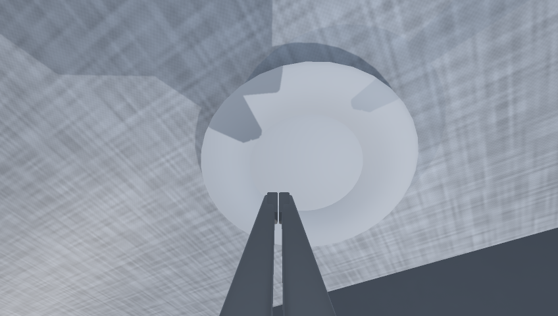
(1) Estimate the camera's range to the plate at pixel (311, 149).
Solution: about 0.175 m
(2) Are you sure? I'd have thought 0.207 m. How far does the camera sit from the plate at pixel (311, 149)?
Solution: about 0.175 m
